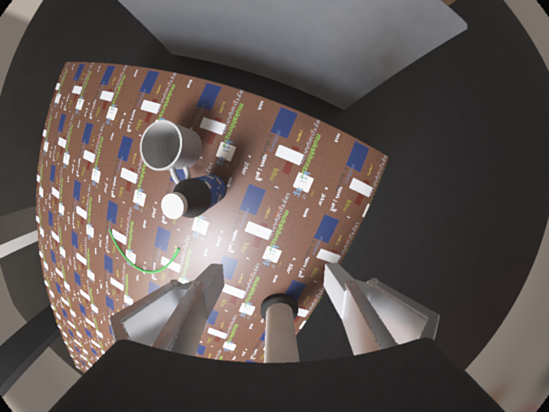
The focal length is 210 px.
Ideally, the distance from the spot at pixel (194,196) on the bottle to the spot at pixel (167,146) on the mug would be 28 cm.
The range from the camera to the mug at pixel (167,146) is 37.8 cm.
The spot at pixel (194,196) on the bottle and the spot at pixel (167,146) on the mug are 20.5 cm apart.
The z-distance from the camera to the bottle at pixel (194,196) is 25.3 cm.
